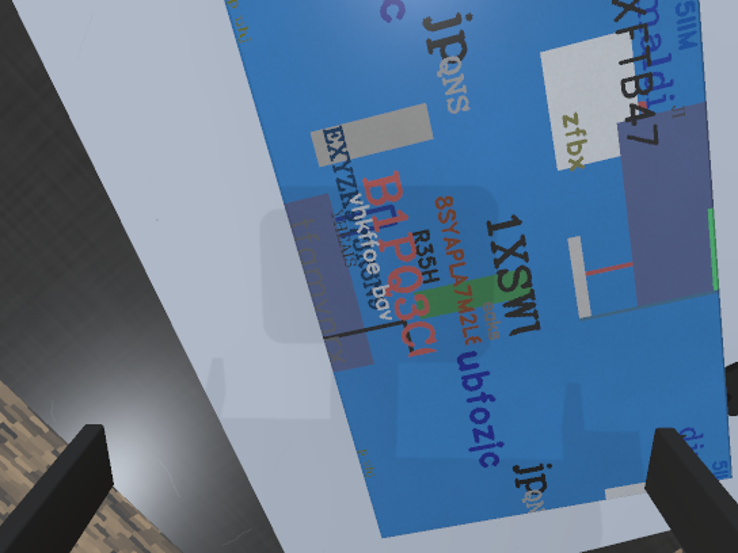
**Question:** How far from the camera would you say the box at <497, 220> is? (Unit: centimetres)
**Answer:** 14.3 centimeters

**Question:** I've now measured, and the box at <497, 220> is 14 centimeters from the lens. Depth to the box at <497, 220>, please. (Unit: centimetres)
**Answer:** 14 centimeters

